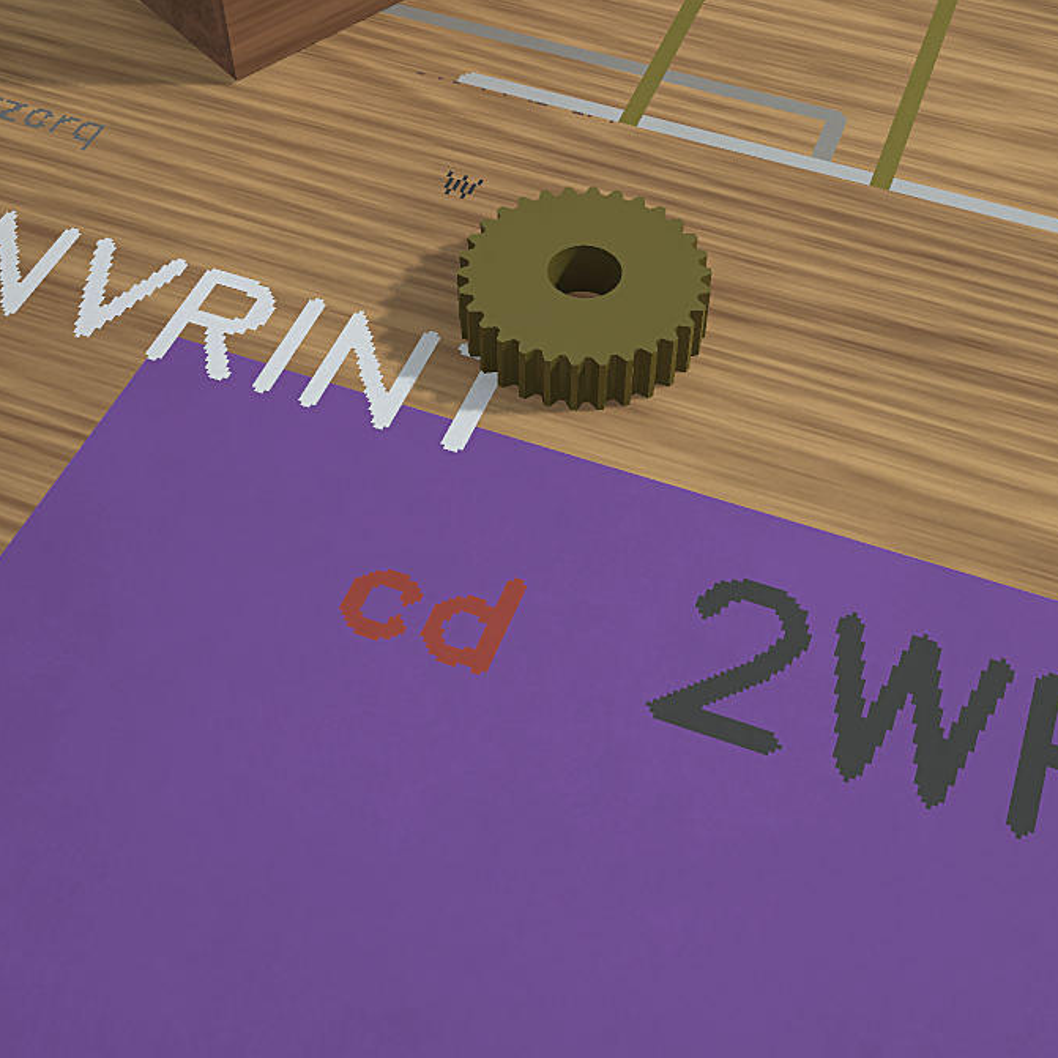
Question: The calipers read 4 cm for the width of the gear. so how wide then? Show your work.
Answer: Physical span ≈ 4.0 cm (from the question)
There's nothing to calculate: the width is 4.0 cm.
